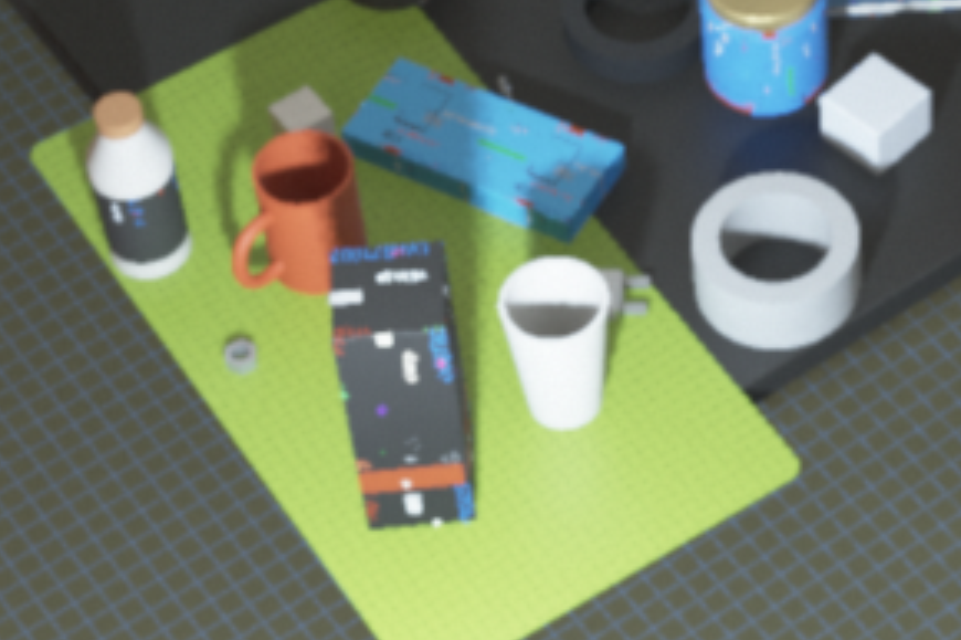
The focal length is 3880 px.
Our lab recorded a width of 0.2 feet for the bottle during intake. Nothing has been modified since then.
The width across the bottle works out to 0.2 feet.
